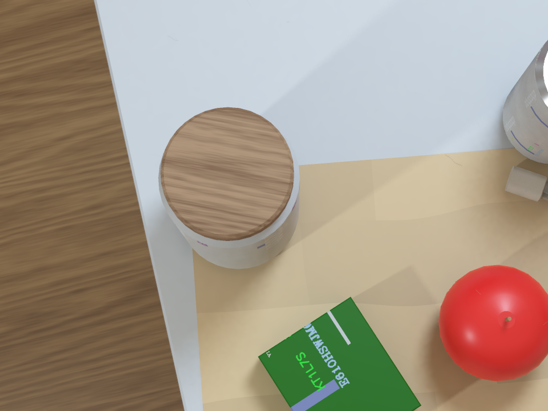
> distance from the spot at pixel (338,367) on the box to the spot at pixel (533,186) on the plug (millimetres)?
185
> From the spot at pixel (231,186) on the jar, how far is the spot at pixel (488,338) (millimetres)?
194
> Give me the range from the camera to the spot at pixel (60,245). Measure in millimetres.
1590
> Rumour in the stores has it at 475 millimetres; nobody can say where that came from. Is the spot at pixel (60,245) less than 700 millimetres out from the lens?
No.
